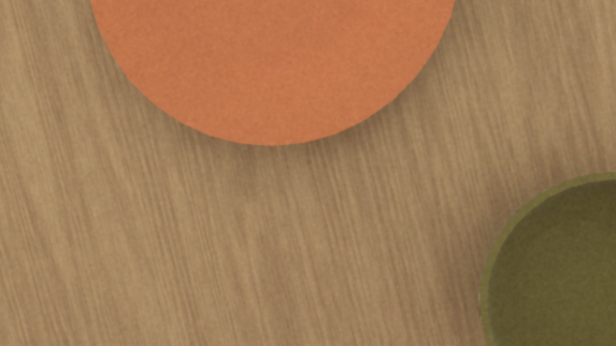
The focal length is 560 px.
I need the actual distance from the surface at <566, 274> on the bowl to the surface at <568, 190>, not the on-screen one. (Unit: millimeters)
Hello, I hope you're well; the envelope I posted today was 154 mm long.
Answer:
Roughly 44 mm
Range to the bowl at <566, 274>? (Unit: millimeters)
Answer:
Roughly 253 mm
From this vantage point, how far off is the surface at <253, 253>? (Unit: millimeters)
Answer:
Roughly 263 mm
